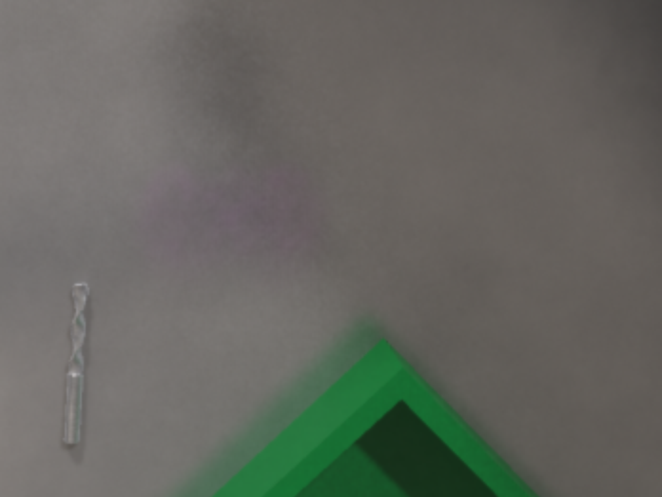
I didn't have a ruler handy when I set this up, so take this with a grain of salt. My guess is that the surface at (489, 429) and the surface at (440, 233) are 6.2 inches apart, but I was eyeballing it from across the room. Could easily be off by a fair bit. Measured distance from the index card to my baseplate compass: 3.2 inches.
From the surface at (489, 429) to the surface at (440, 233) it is 2.9 inches.
